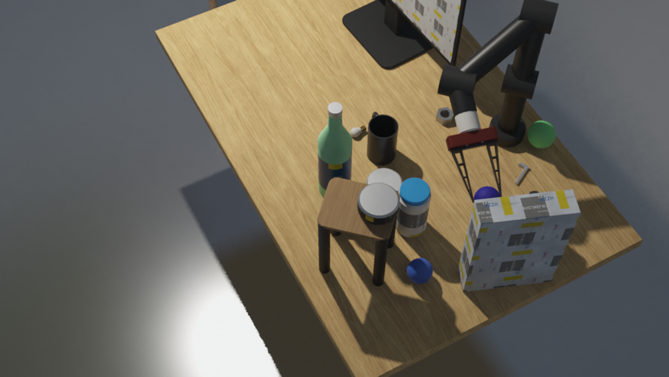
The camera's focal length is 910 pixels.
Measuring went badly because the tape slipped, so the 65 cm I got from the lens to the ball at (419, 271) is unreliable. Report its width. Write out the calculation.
Distance ~ 195.2 cm
Edges: (410, 261), (428, 280)
Size in the image = sqrt((428 - 410)**2 + (280 - 261)**2) = 26 px
Actual size = distance * size in the image / focal length = 195.2 * 26 / 910 = 5.6 cm
